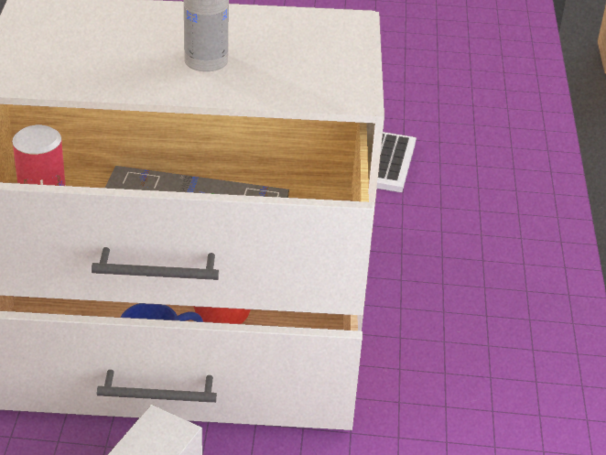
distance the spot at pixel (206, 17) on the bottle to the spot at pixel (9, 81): 0.24 meters.
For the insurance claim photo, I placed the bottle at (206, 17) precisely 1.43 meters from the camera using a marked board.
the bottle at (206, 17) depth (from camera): 1.43 meters.
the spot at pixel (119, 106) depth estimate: 1.42 meters.
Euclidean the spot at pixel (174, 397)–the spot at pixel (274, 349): 0.13 meters.
